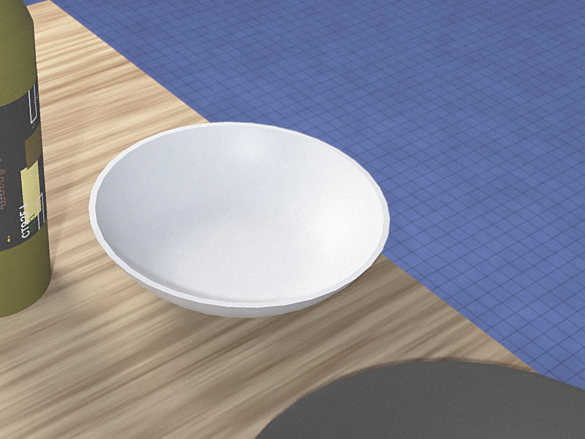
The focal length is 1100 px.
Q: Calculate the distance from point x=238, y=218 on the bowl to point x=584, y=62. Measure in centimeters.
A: 197.3 centimetres.
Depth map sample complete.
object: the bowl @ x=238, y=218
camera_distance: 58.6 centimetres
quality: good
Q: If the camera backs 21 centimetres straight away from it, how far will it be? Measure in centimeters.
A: 79.6 centimetres.
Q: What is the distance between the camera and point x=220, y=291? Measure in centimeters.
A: 54 centimetres.
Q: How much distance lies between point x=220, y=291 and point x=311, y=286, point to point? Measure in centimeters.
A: 4.5 centimetres.
